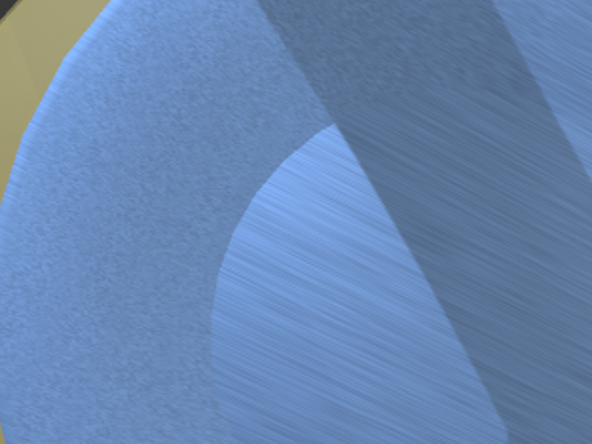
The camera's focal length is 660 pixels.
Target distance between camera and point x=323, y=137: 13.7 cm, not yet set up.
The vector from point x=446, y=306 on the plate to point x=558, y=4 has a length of 9.2 cm.
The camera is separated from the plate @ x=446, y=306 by 20 cm.
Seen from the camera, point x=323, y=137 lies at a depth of 20.5 cm.
